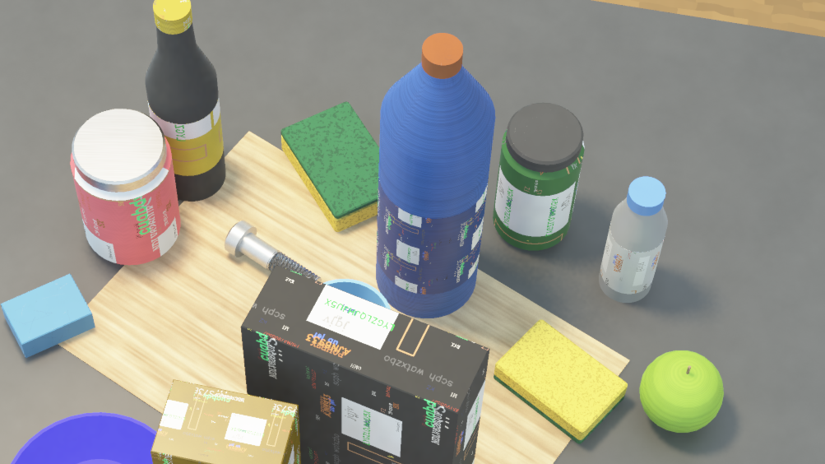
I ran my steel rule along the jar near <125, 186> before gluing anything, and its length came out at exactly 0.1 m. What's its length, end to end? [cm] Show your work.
Physical span = 10.0 cm (as stated)
No estimate is needed, so the answer is 10.0 cm.
